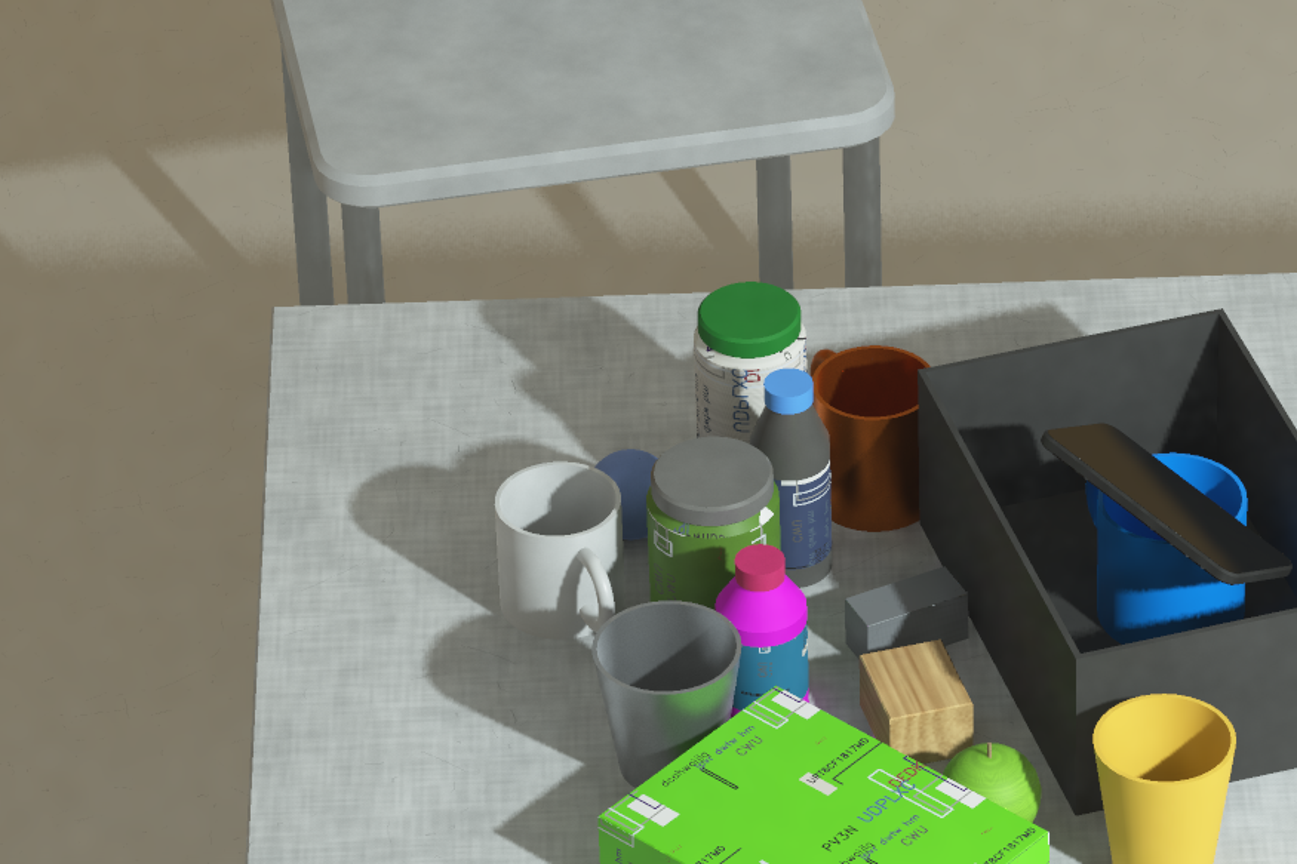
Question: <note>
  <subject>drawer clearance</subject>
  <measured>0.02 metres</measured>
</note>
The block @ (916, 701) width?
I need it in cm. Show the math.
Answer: Depth ≈ 437.9 cm
Edge pixels: (865, 714), (967, 694)
Size in the image = sqrt((967 - 865)^2 + (714 - 694)^2) = 104 px
Focal length ≈ 7290 px
Physical size = depth * size in the image / focal length = 437.9 * 104 / 7290 = 6.2 cm
